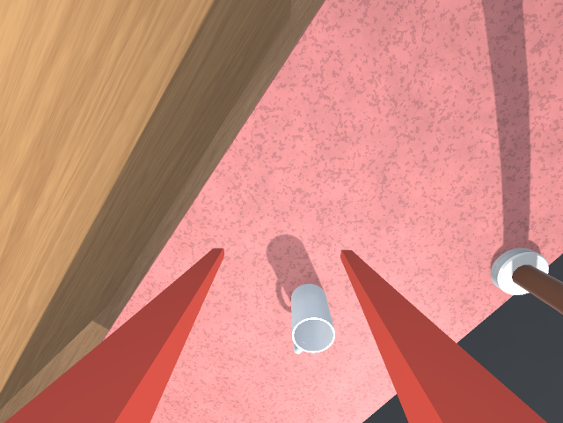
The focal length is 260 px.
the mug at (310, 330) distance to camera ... 47.5 cm.
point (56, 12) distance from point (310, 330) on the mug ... 56.8 cm.
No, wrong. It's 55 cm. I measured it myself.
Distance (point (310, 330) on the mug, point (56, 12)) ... 55 cm.
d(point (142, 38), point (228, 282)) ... 43.6 cm.
